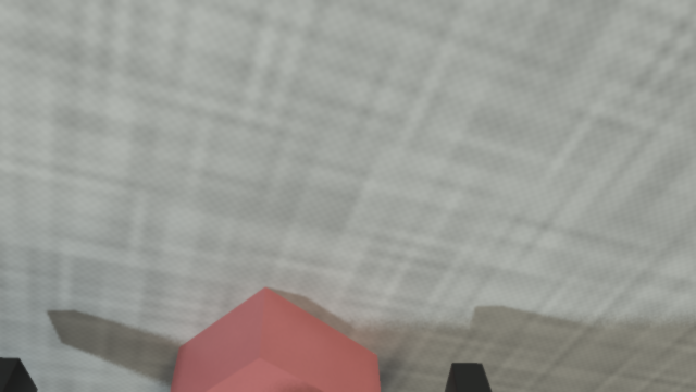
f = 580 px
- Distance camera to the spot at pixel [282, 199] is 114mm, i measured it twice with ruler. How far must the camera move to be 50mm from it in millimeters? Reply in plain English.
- It works out to 64mm.
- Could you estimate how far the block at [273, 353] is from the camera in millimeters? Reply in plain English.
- 120mm from the camera.
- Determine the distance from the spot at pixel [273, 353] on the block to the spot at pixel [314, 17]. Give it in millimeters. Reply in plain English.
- Straight line: 68mm.
